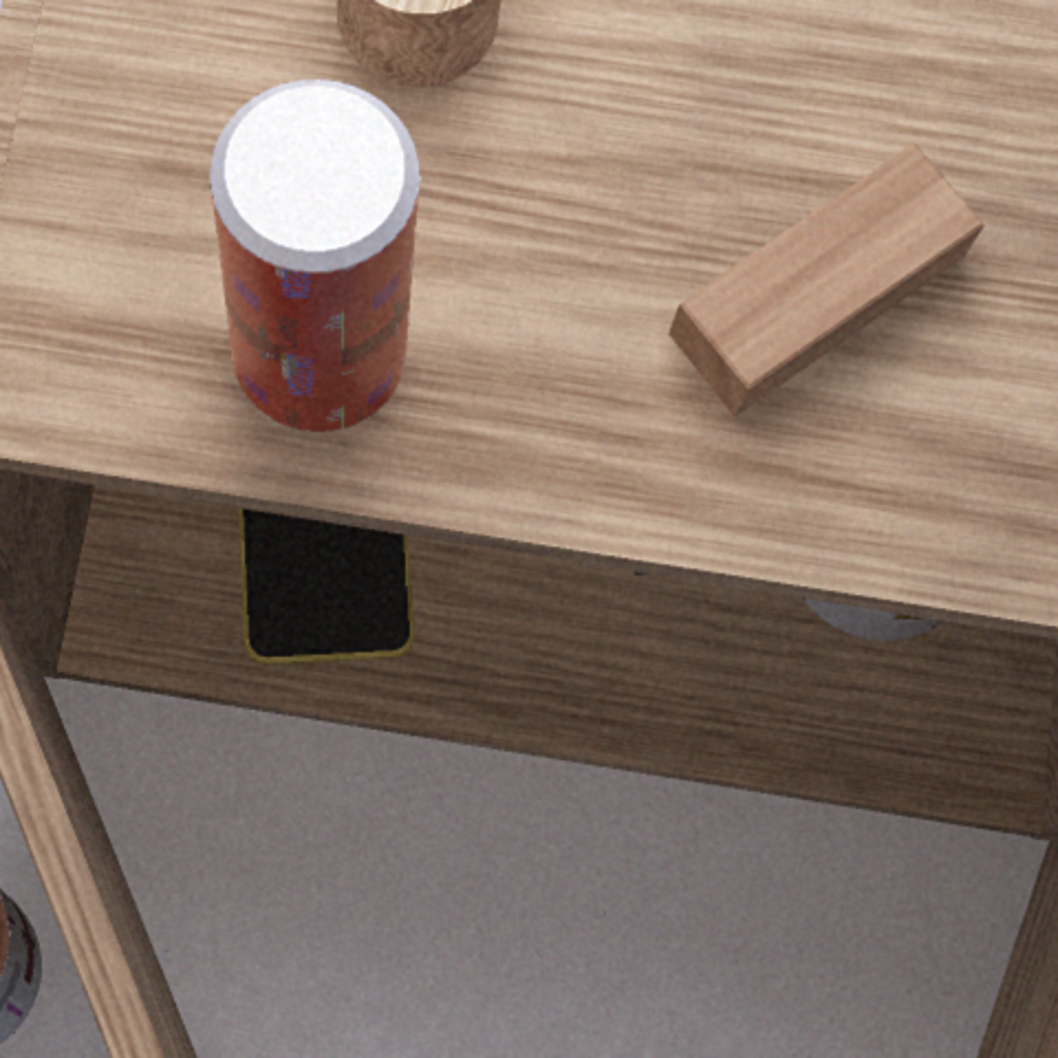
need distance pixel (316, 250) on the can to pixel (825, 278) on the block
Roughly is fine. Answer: 19 centimeters
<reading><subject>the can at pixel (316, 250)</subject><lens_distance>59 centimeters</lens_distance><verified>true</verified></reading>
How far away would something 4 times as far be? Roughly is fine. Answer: 236 centimeters
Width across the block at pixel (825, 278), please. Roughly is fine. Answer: 4 centimeters
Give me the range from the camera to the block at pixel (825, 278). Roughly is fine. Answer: 70 centimeters
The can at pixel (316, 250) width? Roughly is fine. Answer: 5 centimeters
